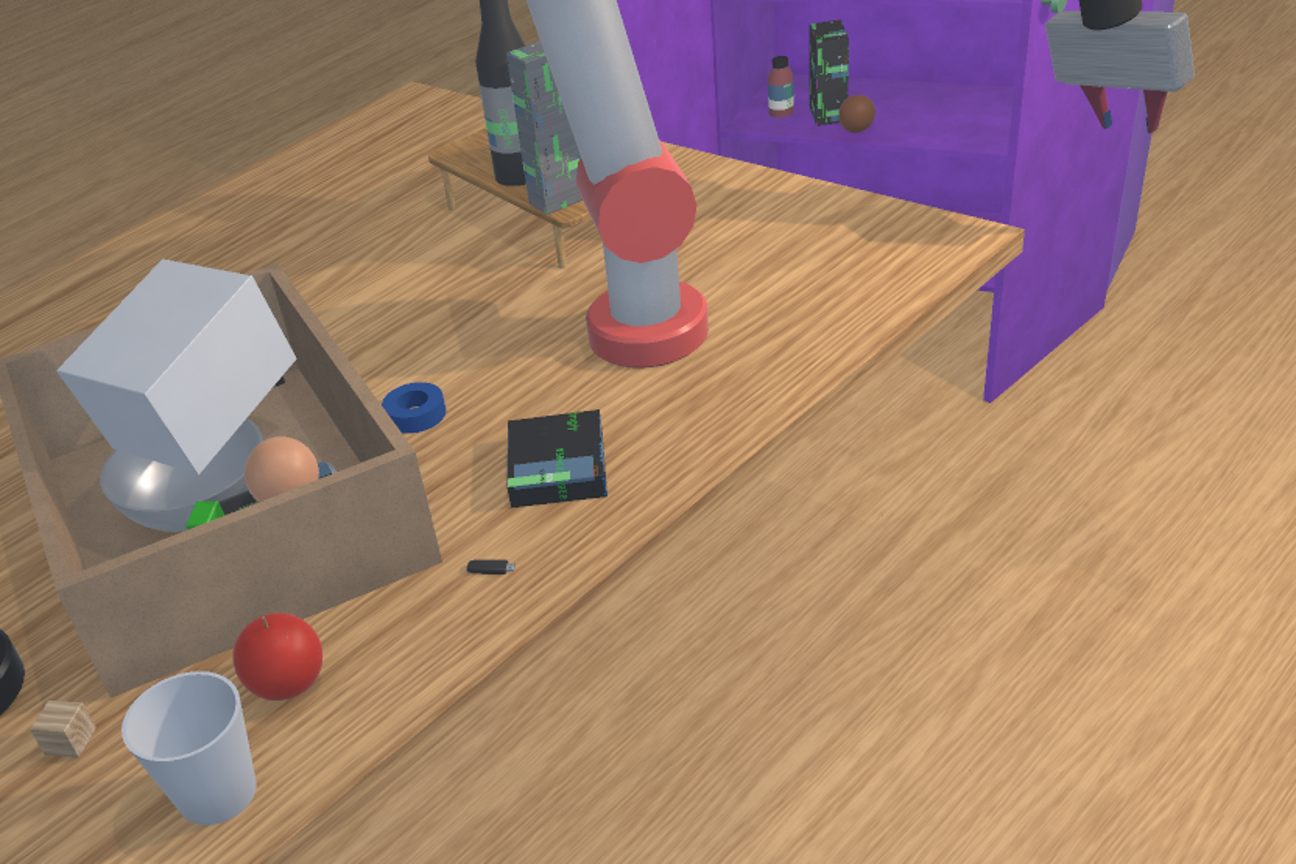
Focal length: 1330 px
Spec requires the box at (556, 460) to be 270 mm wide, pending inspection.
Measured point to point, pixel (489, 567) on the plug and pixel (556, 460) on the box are 132 mm apart.
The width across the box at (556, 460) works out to 87 mm.
